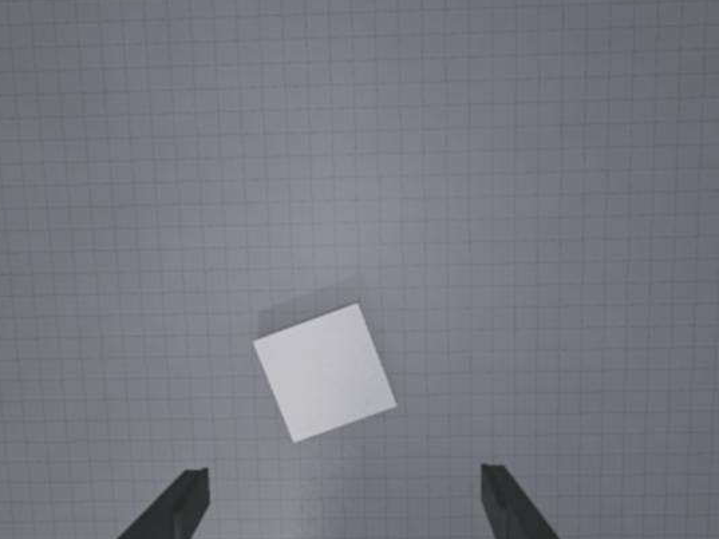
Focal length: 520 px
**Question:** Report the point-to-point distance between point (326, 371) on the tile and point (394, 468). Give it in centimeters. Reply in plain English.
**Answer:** Looks like 6.5 cm.

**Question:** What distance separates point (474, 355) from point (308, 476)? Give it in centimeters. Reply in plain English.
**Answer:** Close to 10.8 cm.

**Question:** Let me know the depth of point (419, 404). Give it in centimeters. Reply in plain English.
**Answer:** 26.9 cm, roughly.

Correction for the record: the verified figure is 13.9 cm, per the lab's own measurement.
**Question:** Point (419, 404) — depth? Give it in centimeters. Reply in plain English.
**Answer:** The answer is 13.9 cm.

